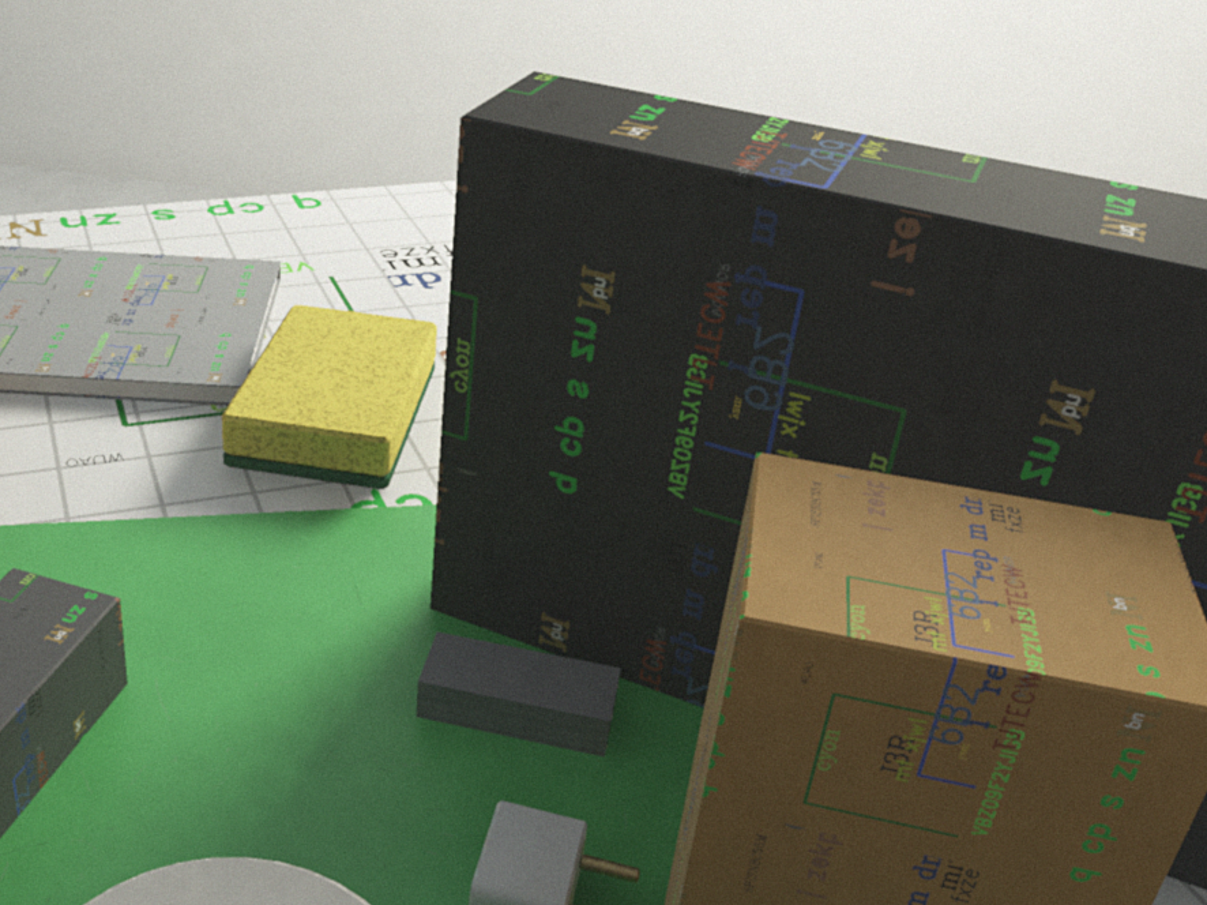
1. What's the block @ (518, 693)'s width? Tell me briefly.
The physical width of the block @ (518, 693) comes out to 3 centimetres.
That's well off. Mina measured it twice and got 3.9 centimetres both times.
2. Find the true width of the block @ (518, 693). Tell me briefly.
For the block @ (518, 693), the width is 3.9 centimetres.
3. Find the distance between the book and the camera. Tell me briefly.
The camera is separated from the book by 87.2 centimetres.
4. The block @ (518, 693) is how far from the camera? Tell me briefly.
The depth of the block @ (518, 693) is 58.3 centimetres.
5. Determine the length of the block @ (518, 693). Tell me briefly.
The true length of the block @ (518, 693), not its pixel size, is 8.2 centimetres.
